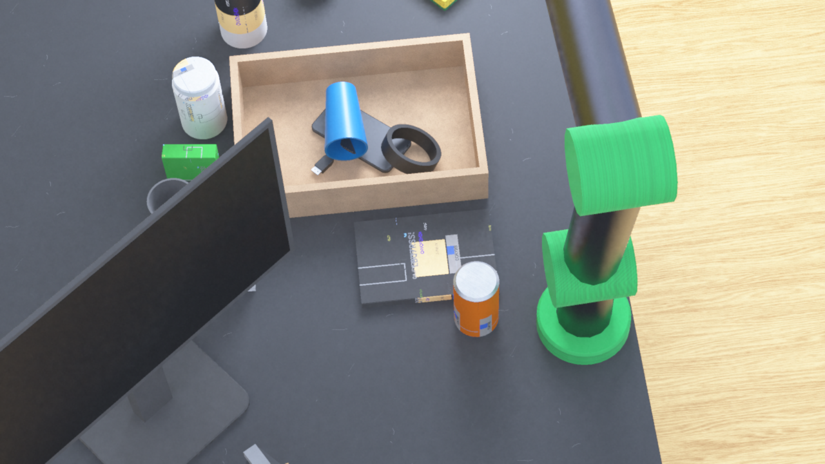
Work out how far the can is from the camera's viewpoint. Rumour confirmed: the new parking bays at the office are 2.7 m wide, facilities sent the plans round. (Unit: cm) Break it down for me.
Real size ~ 6.4 cm
Edges: (454, 299), (498, 299)
Size in pixels = 498 - 454 = 44 px
Focal length ~ 1890 px
Distance = focal length * real size / size in pixels = 1890 * 6.4 / 44 = 274.9 cm
